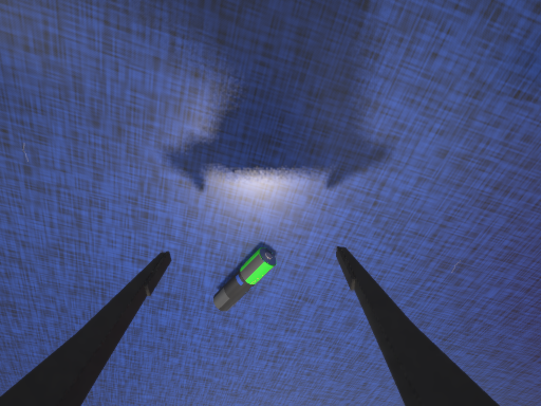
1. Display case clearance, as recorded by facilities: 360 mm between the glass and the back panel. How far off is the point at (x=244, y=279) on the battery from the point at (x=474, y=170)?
185 mm.
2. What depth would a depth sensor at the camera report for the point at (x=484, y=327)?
228 mm.
